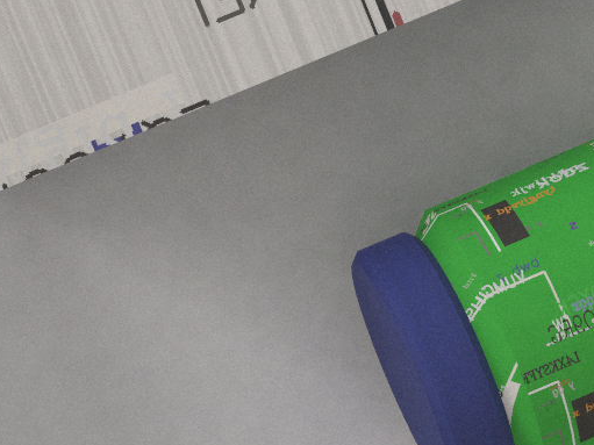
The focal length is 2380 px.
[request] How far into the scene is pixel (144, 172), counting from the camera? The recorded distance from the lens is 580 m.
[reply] 580 m can't be right. It looks like about 578 millimeters.
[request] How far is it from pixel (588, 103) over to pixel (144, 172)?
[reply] Around 110 millimeters
